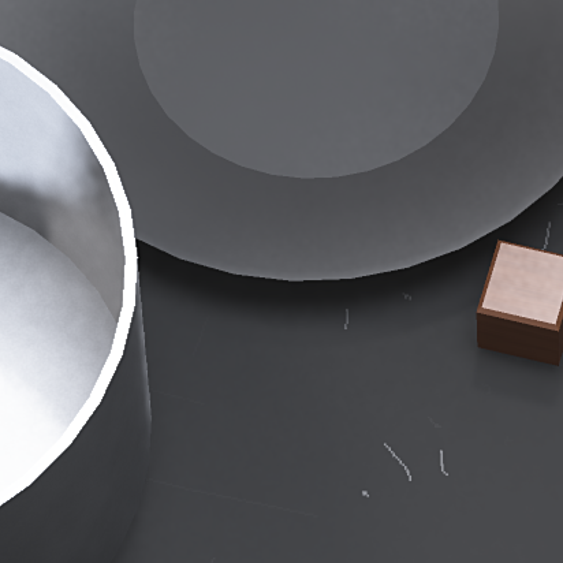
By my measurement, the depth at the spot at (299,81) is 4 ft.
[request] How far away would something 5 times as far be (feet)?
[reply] 20
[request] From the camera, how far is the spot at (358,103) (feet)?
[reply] 4
